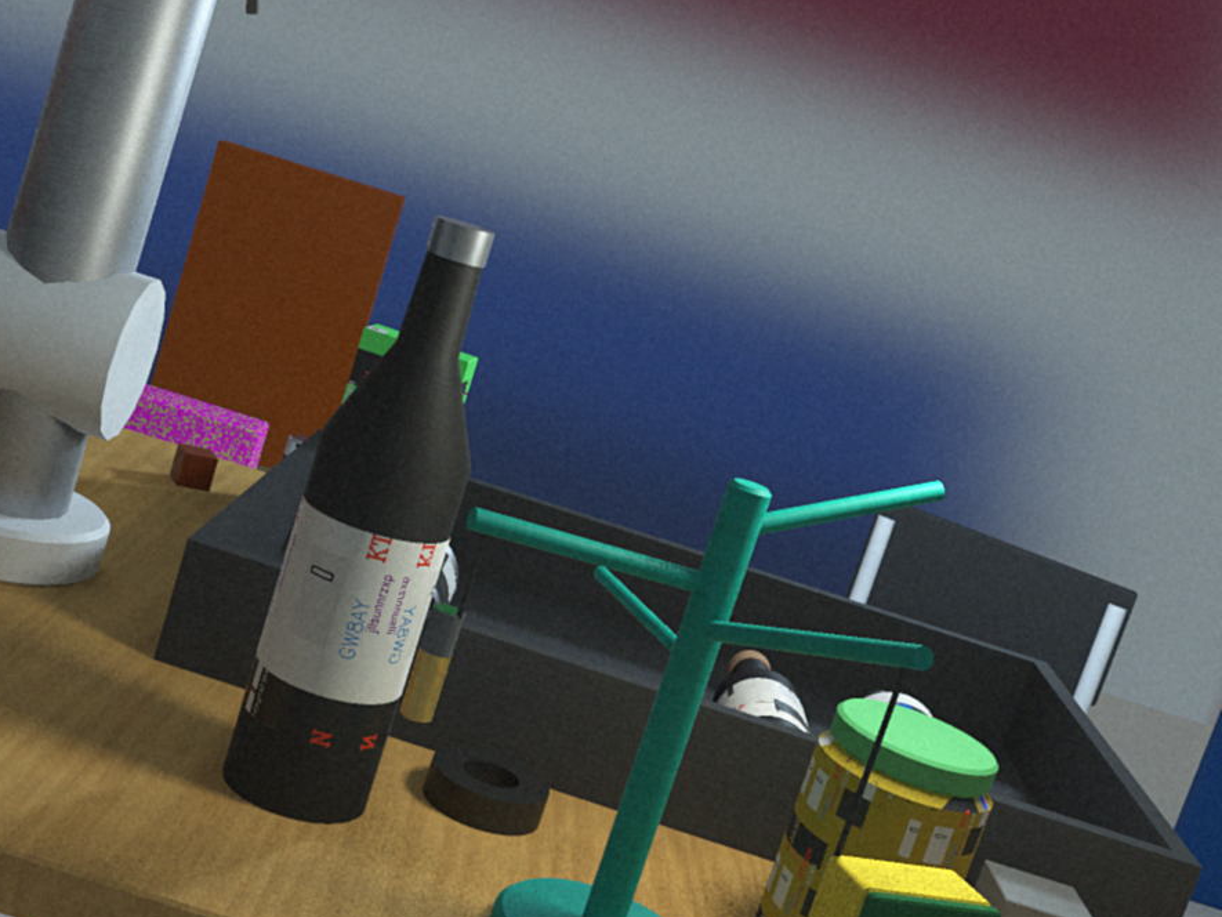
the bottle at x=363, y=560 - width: 2.9 inches
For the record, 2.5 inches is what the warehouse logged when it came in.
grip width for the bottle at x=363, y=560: 2.5 inches
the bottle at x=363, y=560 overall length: 10.3 inches
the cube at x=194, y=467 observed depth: 47.7 inches
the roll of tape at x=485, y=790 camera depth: 31.7 inches
